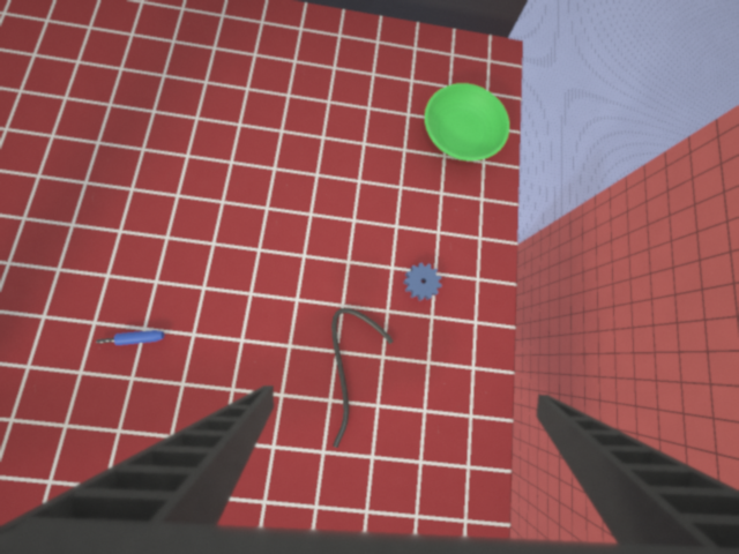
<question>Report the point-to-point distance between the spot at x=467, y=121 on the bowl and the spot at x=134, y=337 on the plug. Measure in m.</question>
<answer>0.419 metres</answer>
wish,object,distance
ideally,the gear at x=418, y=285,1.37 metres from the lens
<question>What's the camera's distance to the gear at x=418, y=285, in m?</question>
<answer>0.382 metres</answer>
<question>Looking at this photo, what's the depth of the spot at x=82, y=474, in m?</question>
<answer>0.329 metres</answer>
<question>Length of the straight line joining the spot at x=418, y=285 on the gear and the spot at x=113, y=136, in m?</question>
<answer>0.361 metres</answer>
